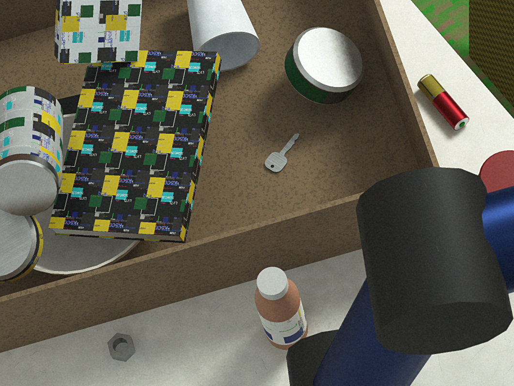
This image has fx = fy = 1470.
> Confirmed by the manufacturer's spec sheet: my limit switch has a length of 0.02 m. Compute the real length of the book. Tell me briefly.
0.22 m, roughly.
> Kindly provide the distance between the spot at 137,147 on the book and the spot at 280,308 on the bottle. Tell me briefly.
Somewhere around 0.25 m.
